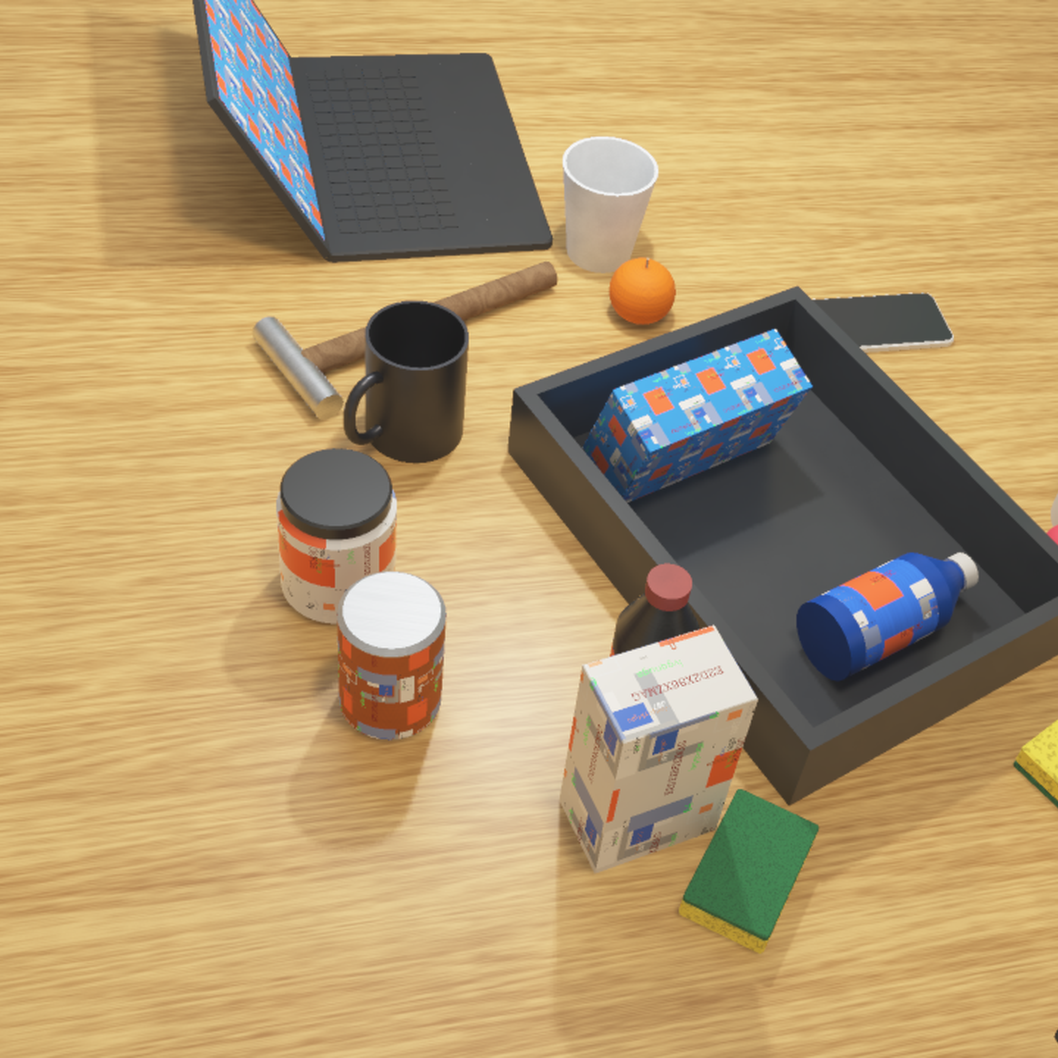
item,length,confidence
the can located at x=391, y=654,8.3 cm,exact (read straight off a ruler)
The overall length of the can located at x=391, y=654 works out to 8.3 cm.
